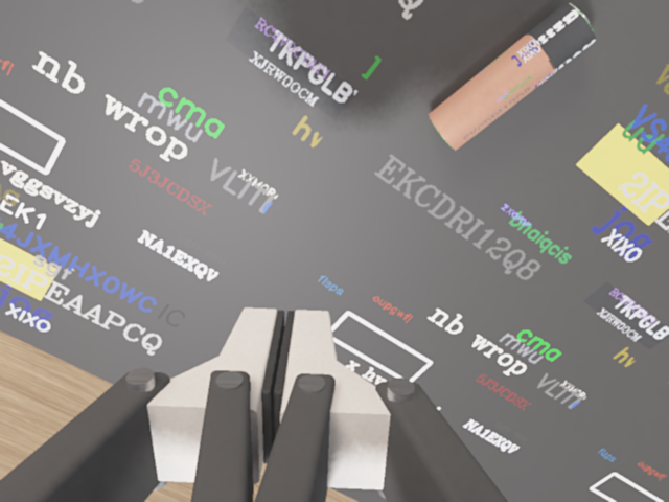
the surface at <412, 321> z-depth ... 0.228 m.
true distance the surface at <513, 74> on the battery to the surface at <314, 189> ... 0.075 m.
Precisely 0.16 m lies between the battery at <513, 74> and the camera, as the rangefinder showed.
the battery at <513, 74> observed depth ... 0.16 m.
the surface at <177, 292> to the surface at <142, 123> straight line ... 0.066 m.
